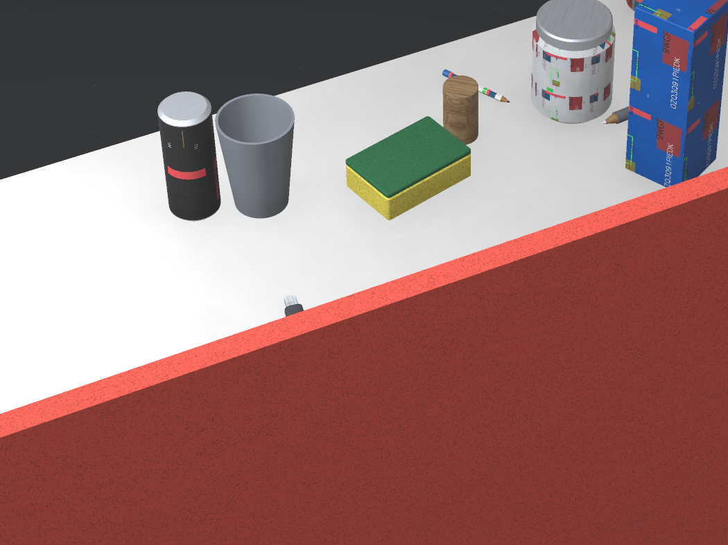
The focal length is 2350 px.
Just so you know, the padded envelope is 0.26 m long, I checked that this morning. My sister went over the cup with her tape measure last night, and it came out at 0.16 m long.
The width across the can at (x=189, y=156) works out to 0.07 m.
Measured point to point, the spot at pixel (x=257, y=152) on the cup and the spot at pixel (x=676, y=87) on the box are 0.54 m apart.
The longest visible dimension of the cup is 0.16 m.
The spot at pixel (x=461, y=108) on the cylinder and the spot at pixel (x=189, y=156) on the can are 0.38 m apart.
